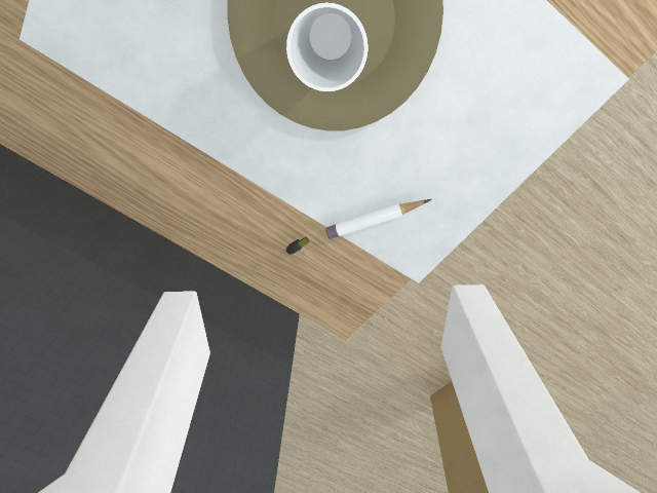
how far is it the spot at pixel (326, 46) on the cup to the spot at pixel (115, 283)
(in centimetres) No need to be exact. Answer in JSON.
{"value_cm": 50}
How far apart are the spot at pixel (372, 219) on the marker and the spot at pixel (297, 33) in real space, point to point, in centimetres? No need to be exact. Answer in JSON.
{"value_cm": 23}
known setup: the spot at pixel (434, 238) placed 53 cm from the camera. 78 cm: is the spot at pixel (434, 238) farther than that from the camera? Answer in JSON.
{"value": false}
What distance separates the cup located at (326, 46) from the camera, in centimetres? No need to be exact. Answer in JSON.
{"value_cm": 41}
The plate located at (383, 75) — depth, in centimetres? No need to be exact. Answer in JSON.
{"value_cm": 42}
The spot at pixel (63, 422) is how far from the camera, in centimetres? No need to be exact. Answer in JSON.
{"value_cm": 49}
